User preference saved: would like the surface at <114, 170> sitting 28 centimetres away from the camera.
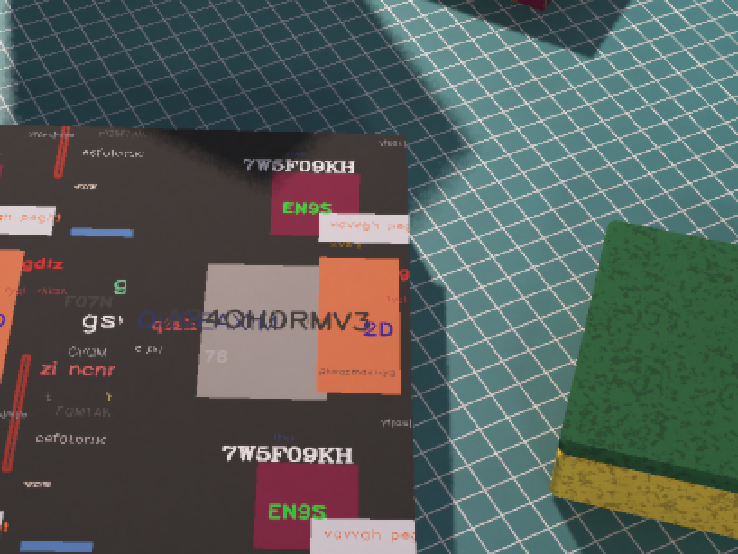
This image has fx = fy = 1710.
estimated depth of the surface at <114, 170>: 52 centimetres
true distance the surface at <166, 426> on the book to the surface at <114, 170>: 10 centimetres
